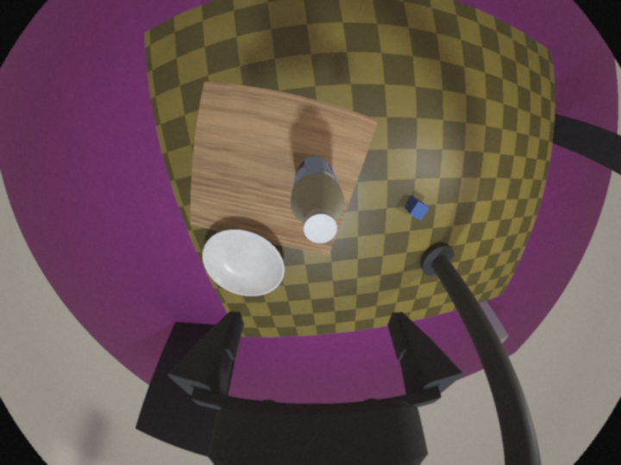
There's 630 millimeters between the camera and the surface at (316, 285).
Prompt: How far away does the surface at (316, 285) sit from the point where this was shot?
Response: 630 millimeters.

